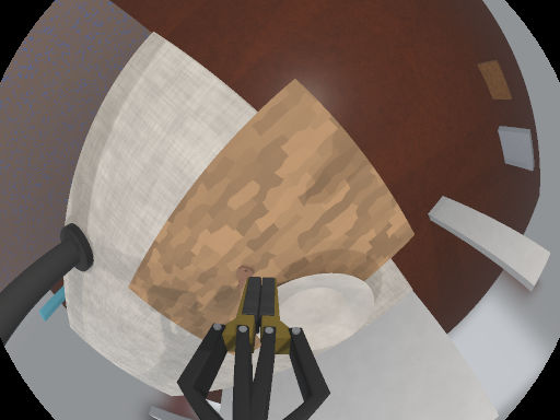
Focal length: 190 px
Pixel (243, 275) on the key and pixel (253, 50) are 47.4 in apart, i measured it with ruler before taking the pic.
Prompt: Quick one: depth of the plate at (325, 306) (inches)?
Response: 9.7 in

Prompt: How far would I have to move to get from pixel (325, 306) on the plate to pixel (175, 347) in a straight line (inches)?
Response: 12.9 in

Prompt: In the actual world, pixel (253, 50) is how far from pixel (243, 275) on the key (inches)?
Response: 47.4 in

